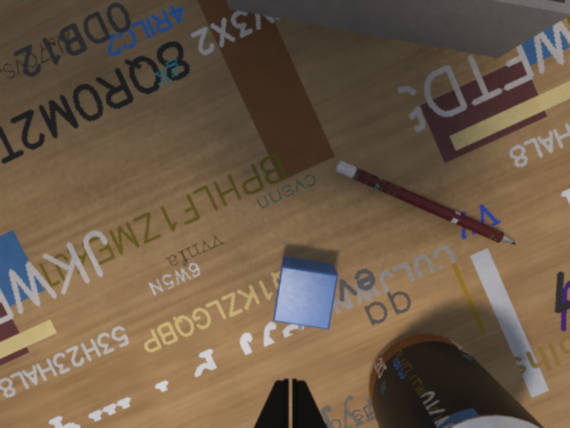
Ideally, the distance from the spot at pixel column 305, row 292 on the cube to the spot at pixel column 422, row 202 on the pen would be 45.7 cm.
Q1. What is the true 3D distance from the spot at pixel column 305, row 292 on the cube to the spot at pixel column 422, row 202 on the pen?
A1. 9.4 cm.

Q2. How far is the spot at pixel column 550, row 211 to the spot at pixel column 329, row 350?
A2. 17 cm.

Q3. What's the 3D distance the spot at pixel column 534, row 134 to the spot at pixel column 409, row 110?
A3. 8.2 cm.

